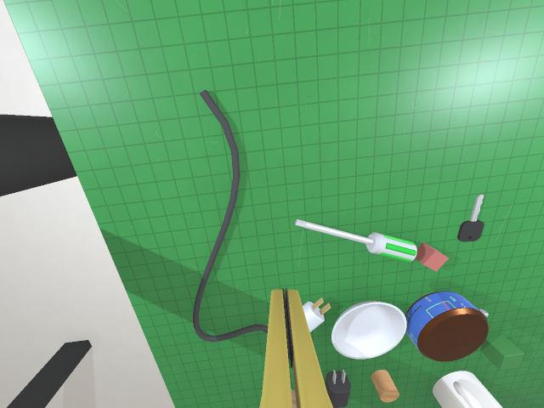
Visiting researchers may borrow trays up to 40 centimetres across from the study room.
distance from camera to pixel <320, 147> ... 20.4 centimetres
